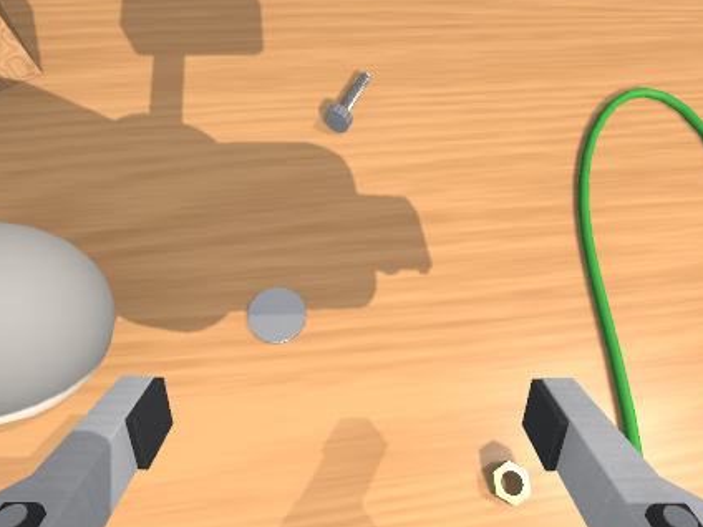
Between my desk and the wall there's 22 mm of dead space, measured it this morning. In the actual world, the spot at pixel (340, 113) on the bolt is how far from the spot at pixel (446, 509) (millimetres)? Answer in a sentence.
Taking depth into account, the spot at pixel (340, 113) on the bolt and the spot at pixel (446, 509) are 185 mm apart.
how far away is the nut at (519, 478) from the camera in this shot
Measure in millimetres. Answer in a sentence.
The camera is separated from the nut at (519, 478) by 154 mm.
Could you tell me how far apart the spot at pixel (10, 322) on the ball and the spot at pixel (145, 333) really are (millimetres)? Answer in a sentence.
A string stretched from the spot at pixel (10, 322) on the ball to the spot at pixel (145, 333) would measure 61 mm.
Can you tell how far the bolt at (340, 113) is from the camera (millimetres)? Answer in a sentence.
Relative to the camera, the bolt at (340, 113) sits at a depth of 217 mm.
